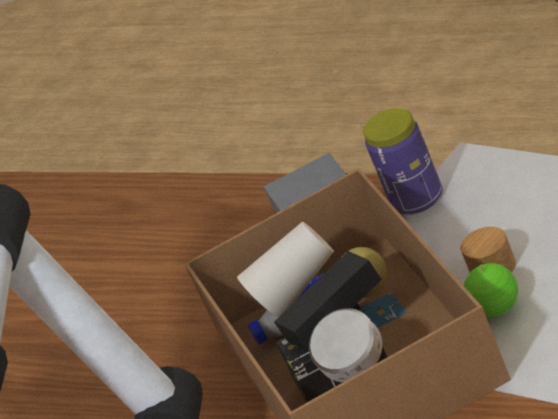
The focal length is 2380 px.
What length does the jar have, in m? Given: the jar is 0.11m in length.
0.11m

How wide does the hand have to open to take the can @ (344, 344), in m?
About 0.07m

